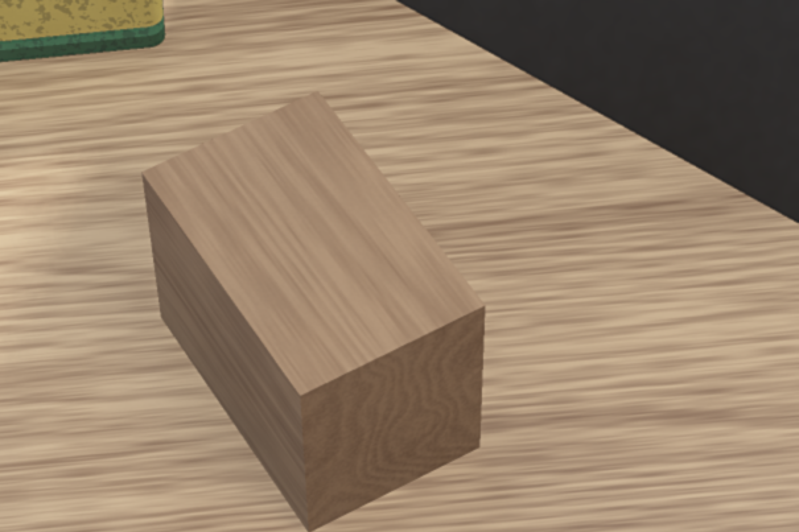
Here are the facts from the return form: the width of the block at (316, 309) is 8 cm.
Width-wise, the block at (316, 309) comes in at 8 cm.
